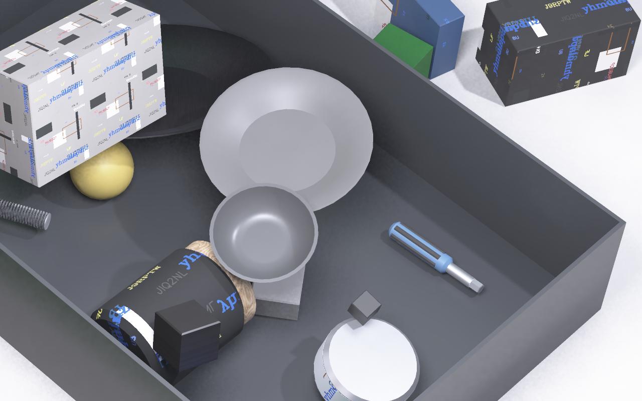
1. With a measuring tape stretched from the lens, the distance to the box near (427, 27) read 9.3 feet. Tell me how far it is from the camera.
9.3 feet
